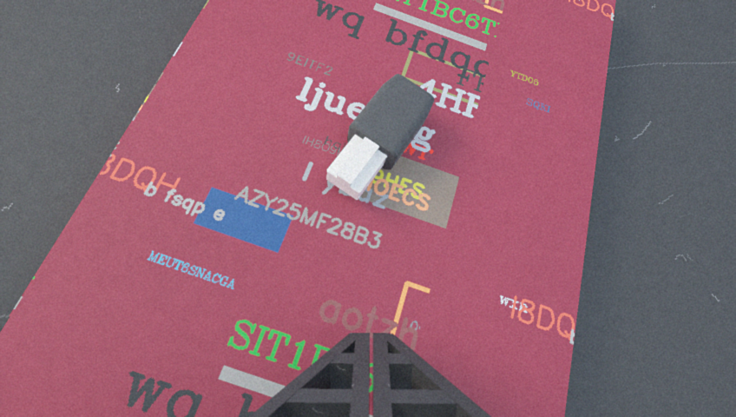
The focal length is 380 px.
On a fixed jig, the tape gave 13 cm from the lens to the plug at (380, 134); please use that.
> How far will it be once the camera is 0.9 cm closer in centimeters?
12.1 cm.
